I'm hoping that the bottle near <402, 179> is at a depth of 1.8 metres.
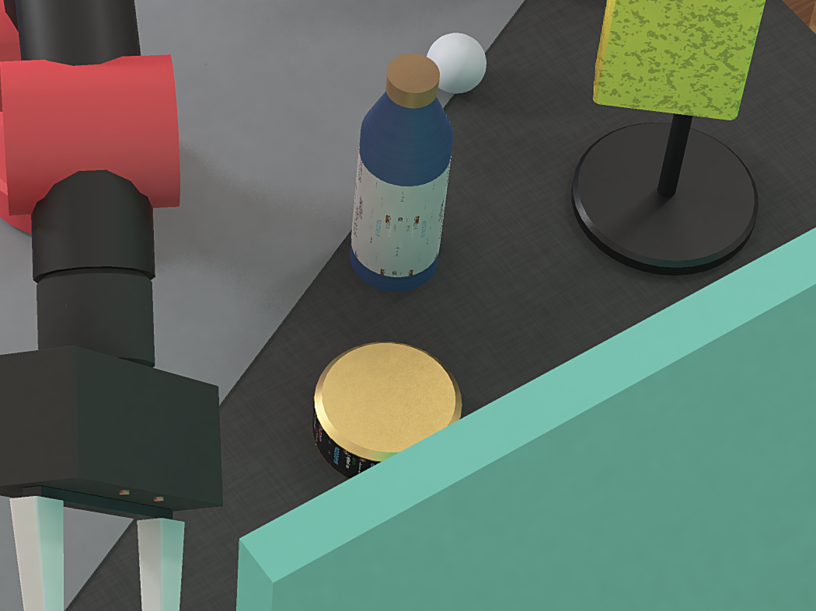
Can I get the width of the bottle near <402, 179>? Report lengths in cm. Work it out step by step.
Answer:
Depth ≈ 164.8 cm
Edge pixels: (357, 168), (447, 176)
Apparent size = √((447 − 357)² + (176 − 168)²) = 90 px
Focal length ≈ 2830 px
Actual size = depth × apparent size ÷ focal length = 164.8 × 90 ÷ 2830 = 5.2 cm
